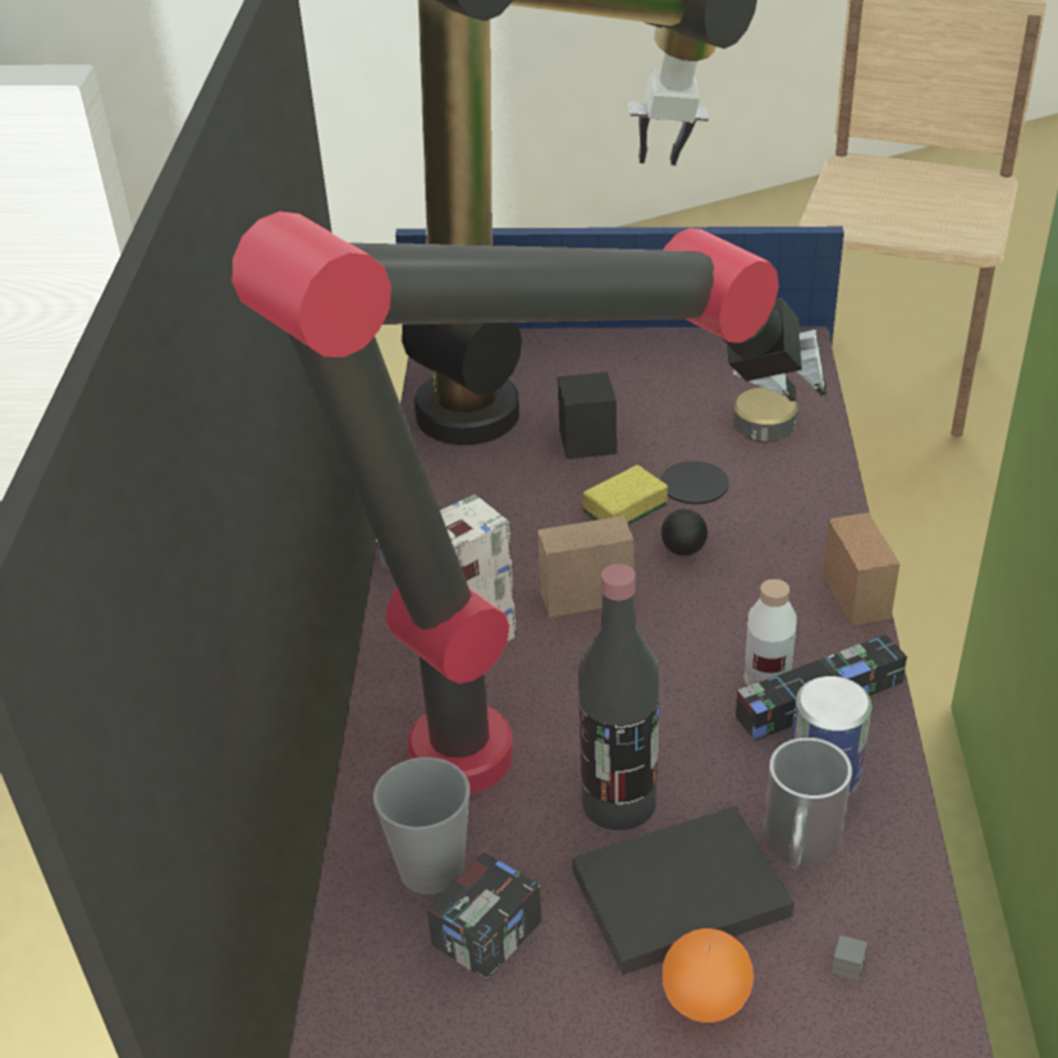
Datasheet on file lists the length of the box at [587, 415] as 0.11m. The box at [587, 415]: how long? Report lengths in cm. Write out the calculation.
Physical size ≈ 11.0 cm (as stated)
So the length is 11.0 cm.
